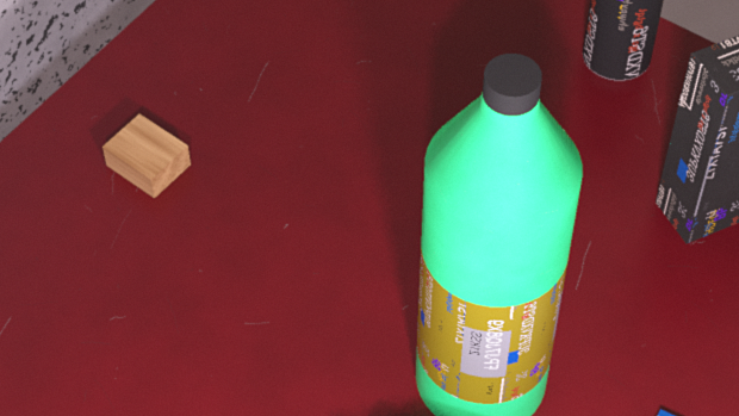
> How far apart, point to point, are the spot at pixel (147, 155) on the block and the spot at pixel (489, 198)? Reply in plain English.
Going straight from the spot at pixel (147, 155) on the block to the spot at pixel (489, 198) covers 15 inches.
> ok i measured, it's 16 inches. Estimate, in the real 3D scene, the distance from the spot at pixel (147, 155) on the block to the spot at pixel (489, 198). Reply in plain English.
Between the spot at pixel (147, 155) on the block and the spot at pixel (489, 198), the distance is 16 inches.
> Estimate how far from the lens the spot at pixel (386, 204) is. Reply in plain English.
The spot at pixel (386, 204) has a depth from the camera of 48.9 inches.
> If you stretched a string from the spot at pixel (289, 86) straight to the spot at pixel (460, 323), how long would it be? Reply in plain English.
The distance from the spot at pixel (289, 86) to the spot at pixel (460, 323) is 14.4 inches.
